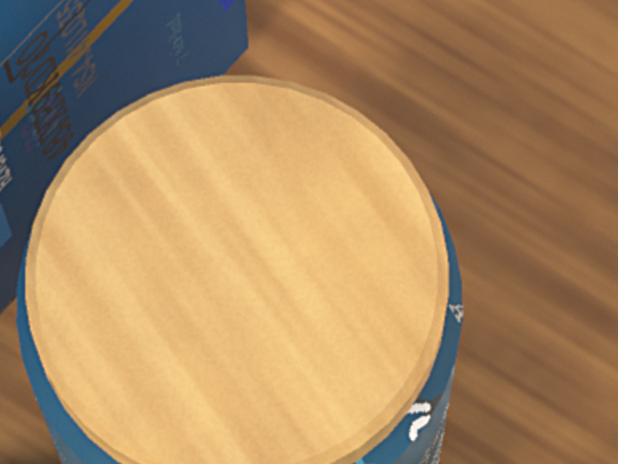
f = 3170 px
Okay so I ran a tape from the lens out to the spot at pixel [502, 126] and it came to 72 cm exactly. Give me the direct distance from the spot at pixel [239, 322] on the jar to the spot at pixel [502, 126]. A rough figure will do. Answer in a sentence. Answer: Taking depth into account, the spot at pixel [239, 322] on the jar and the spot at pixel [502, 126] are 18 cm apart.
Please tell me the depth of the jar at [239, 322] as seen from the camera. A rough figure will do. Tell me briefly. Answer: The jar at [239, 322] is at a depth of 55 cm.
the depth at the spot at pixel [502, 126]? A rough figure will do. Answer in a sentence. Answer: The distance between the lens and the spot at pixel [502, 126] is 72 cm.
